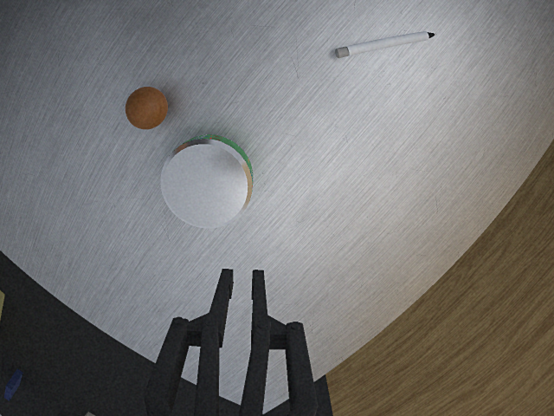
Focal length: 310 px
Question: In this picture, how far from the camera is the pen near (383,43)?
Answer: 255 mm

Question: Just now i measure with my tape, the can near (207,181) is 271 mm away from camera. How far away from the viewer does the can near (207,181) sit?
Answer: 271 mm

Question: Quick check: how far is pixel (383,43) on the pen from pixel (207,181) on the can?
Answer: 208 mm

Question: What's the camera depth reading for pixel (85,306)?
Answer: 362 mm

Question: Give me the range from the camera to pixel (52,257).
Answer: 333 mm

